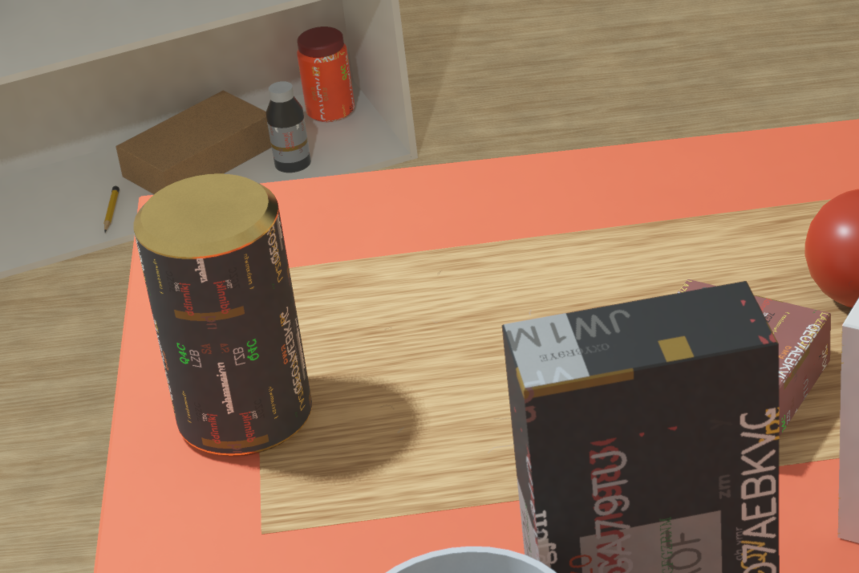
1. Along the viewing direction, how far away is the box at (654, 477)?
~79.7 centimeters
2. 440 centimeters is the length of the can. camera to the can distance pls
~94.7 centimeters
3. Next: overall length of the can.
I think there's been a mix-up: it looks like 13.3 centimeters, not 440 centimeters.
